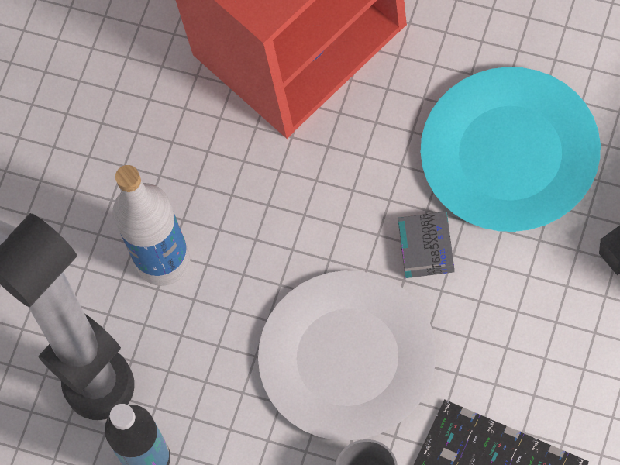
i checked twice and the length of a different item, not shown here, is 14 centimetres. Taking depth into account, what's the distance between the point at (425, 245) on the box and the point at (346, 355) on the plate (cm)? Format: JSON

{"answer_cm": 18}

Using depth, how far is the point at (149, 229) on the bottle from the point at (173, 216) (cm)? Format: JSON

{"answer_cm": 5}

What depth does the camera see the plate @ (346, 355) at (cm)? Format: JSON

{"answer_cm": 299}

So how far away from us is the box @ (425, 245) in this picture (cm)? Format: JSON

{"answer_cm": 301}

